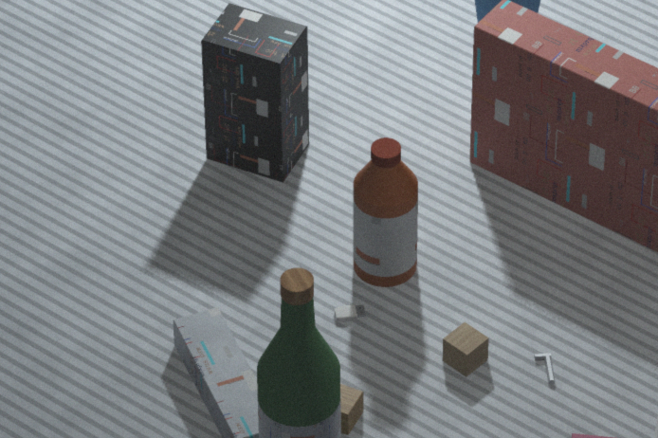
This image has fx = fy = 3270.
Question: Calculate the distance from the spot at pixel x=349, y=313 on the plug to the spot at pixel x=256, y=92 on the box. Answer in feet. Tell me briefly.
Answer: Close to 0.8 ft.

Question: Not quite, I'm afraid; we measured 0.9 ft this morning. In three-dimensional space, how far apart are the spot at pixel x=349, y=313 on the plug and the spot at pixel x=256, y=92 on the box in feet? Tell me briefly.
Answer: Straight line: 0.9 ft.

